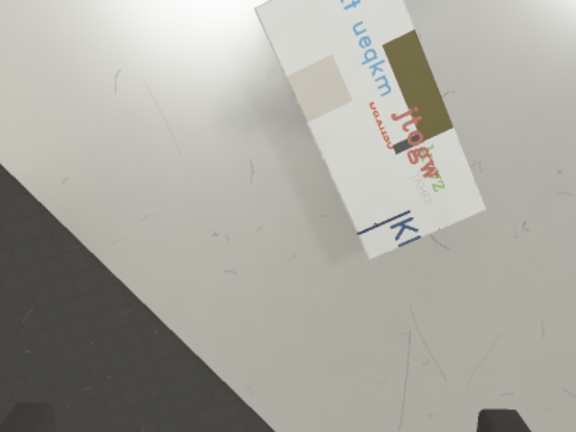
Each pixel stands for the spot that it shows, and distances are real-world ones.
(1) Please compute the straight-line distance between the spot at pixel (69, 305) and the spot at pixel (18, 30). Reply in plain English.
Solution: I'd say 13.1 cm.
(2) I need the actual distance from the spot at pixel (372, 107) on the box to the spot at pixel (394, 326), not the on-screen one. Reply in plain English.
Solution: About 11.1 cm.
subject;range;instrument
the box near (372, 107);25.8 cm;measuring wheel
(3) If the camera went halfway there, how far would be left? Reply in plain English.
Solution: That would be 12.9 cm.
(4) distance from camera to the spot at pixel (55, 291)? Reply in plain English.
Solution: Depth: 30.5 cm.
